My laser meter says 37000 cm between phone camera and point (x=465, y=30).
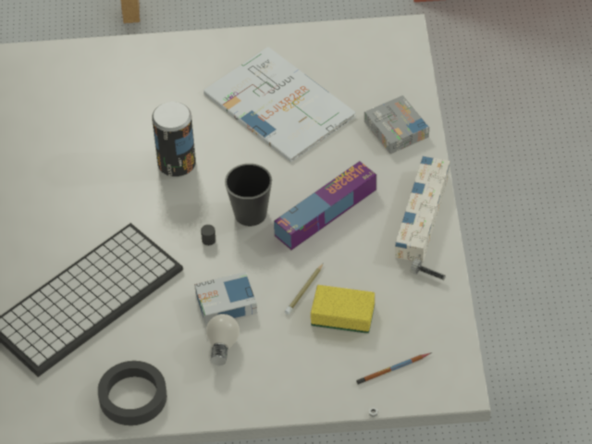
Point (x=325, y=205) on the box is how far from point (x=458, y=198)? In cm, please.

Around 92 cm, point to point.

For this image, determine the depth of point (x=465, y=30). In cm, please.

That 37000 cm doesn't fit this picture. I'd estimate 433 cm.

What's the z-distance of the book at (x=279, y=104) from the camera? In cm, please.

333 cm from the camera.

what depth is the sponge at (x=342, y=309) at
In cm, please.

Maybe 301 cm.

